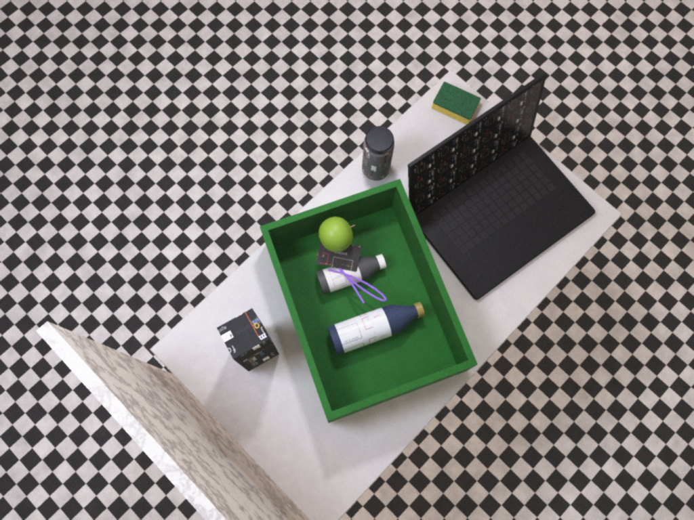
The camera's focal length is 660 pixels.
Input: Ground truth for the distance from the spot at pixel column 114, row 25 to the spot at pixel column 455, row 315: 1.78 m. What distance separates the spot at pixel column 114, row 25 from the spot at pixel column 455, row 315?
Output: 1.78 m.
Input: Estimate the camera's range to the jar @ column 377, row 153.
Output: About 1.32 m.
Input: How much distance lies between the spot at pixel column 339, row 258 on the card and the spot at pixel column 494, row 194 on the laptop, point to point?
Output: About 0.38 m.
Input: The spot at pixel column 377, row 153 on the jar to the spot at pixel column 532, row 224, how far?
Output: About 0.38 m.
